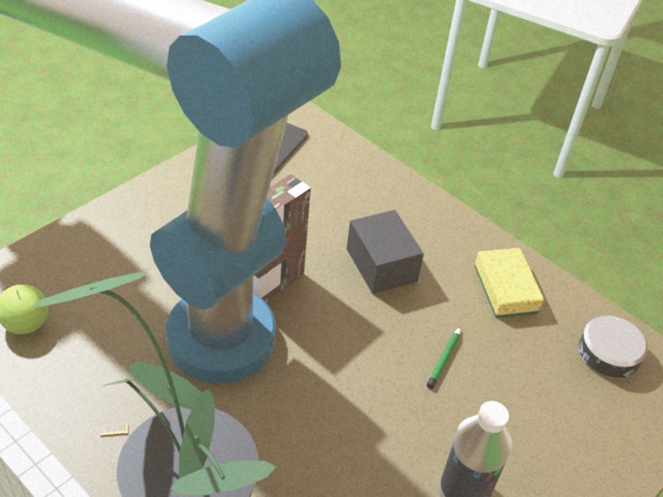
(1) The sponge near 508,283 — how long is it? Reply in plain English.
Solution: The true length of the sponge near 508,283, not its pixel size, is 10.4 cm.
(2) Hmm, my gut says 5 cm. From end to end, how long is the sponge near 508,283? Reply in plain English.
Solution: The span of the sponge near 508,283 along its longest direction is 10.4 cm.
